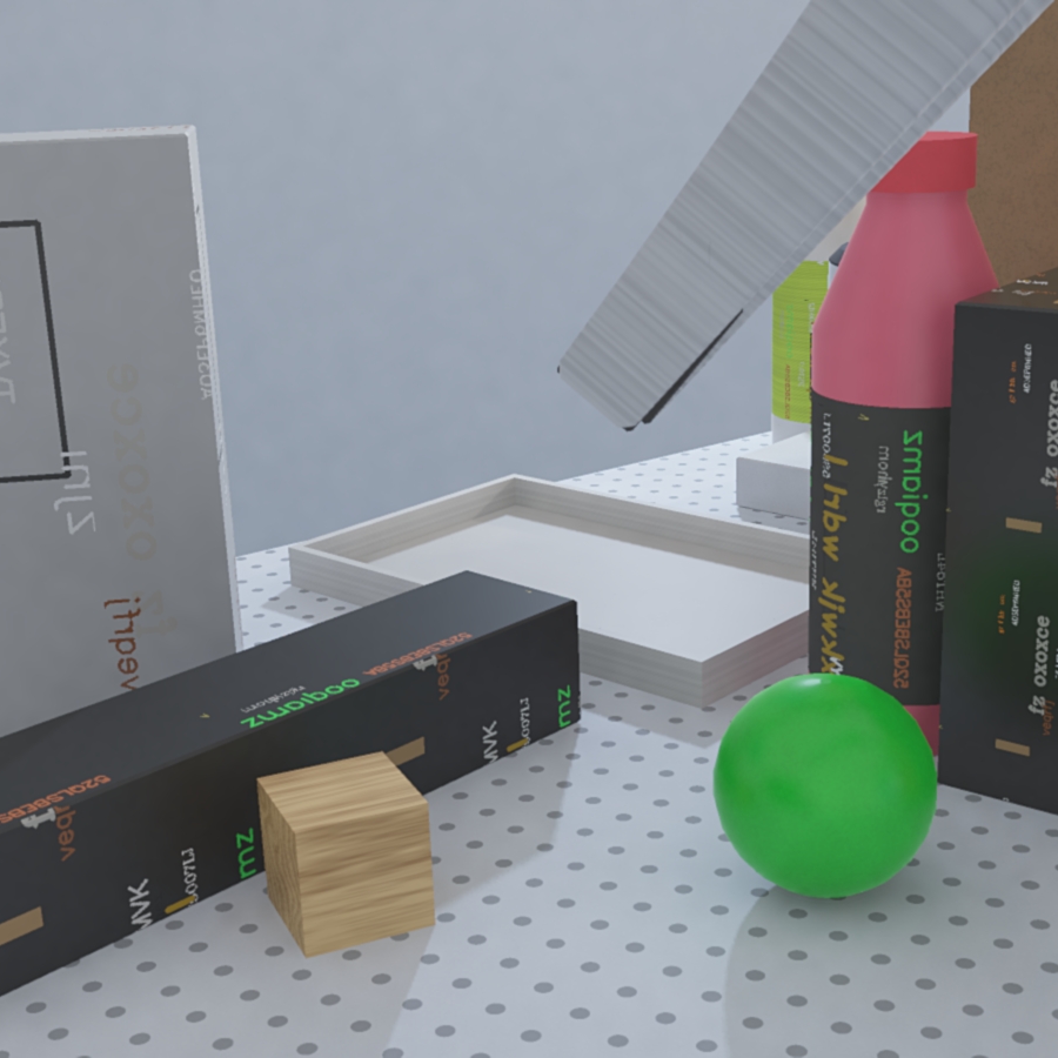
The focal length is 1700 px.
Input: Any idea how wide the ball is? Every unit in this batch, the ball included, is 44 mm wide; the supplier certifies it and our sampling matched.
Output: 44 mm
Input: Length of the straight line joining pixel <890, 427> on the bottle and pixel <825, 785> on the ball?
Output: 101 mm
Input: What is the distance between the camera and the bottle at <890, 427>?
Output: That's 392 mm.
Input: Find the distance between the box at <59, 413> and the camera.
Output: Depth: 423 mm.
